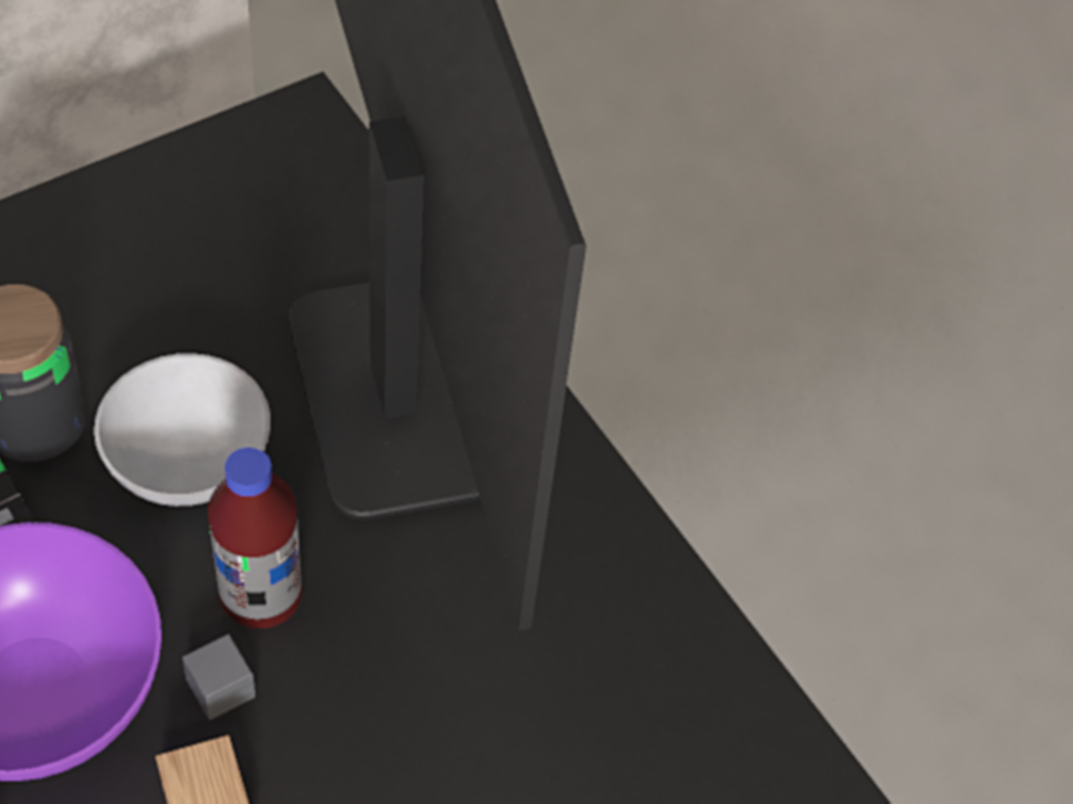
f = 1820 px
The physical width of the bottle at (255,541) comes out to 0.06 metres.
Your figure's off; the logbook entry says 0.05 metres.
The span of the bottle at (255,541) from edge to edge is 0.05 metres.
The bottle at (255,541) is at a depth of 1.05 metres.
